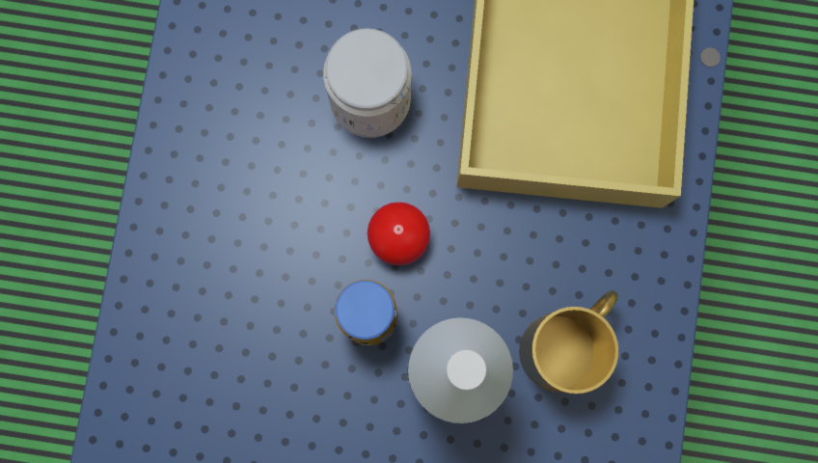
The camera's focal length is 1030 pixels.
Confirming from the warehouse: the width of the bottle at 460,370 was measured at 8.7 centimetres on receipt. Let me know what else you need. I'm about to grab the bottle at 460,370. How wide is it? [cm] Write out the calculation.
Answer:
True span ≈ 8.7 cm (from the question)
There's nothing to calculate: the width is 8.7 cm.
